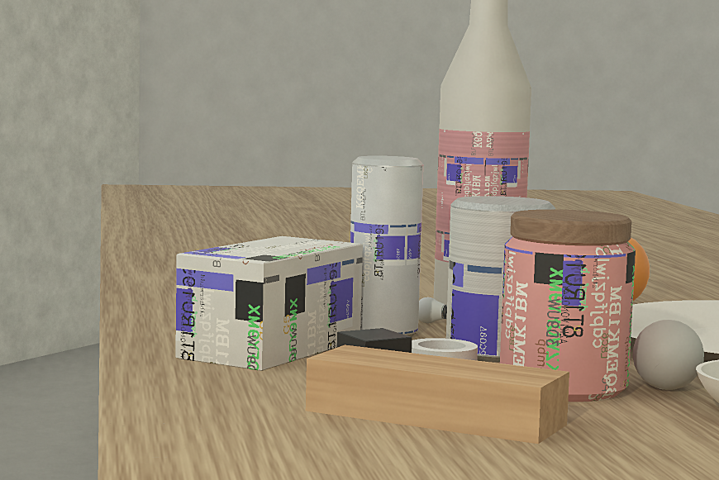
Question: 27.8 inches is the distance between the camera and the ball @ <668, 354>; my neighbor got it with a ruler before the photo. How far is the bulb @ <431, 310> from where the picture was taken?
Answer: That's 34.6 inches.

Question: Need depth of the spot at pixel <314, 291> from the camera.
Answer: Depth: 30.6 inches.

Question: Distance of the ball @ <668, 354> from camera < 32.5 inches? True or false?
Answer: true

